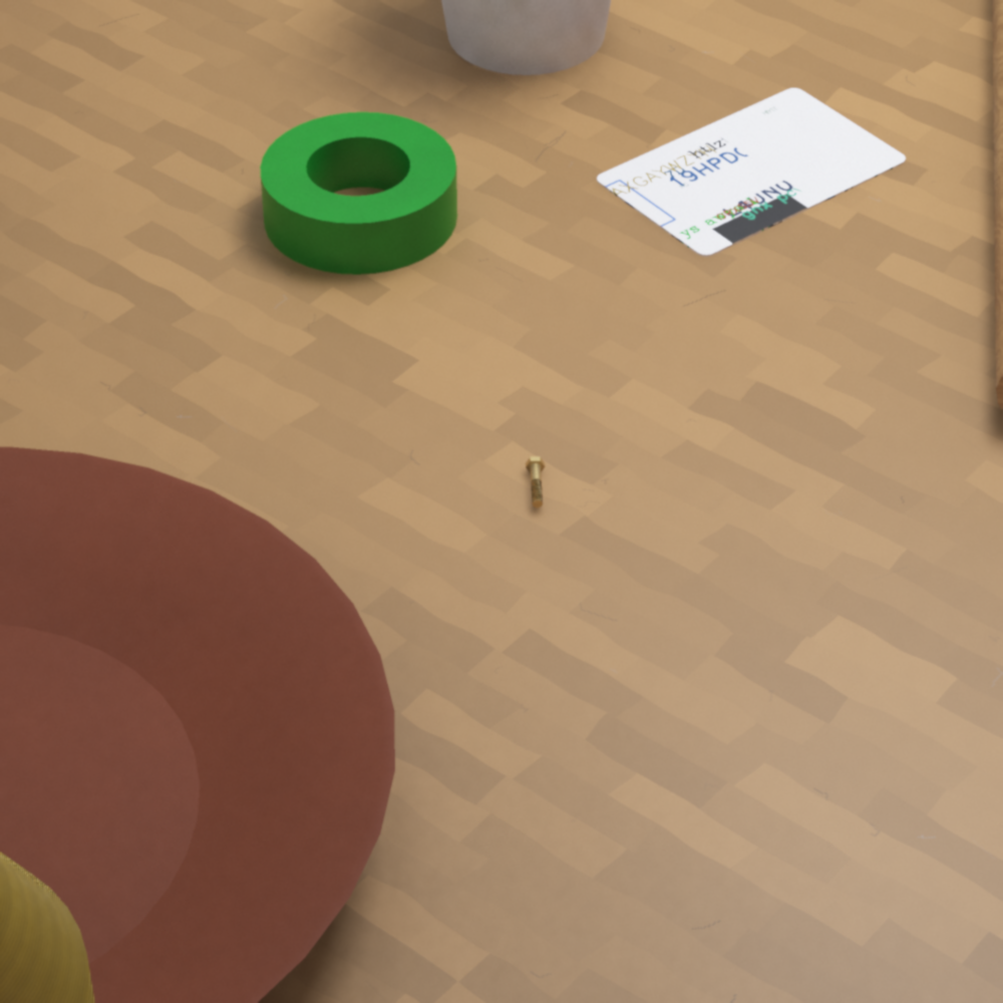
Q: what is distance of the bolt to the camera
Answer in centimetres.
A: I'd say 74.5 cm.
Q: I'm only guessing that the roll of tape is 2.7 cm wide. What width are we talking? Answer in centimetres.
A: About 5.9 cm.
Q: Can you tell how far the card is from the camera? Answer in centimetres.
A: About 86.2 cm.
